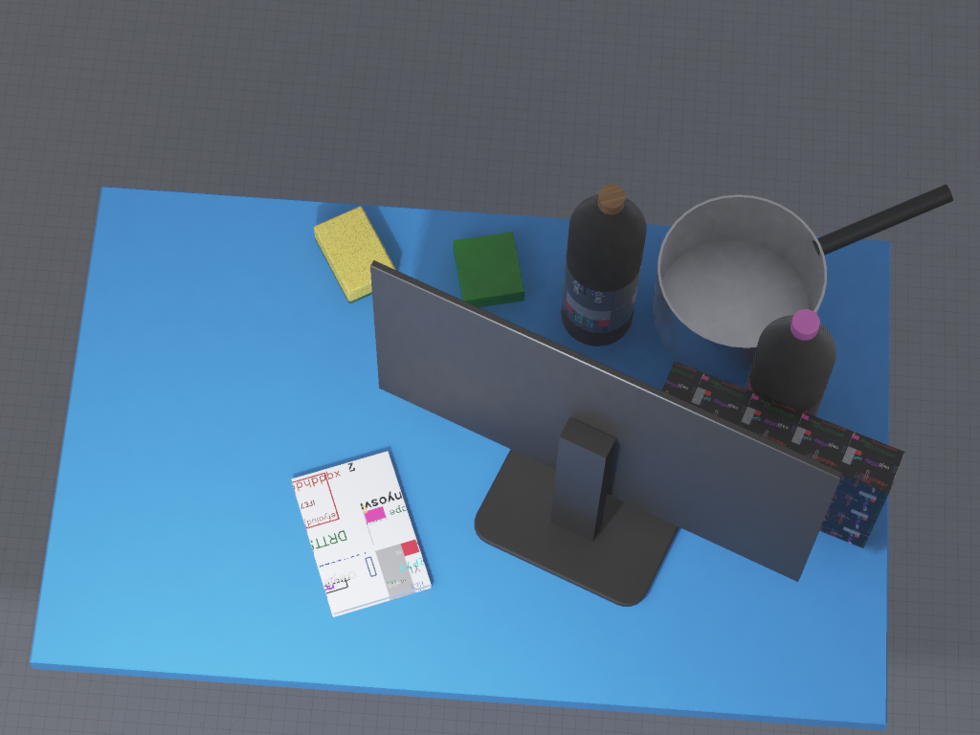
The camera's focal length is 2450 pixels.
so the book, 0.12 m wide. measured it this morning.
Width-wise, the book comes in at 0.12 m.
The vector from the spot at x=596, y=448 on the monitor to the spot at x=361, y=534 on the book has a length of 0.38 m.
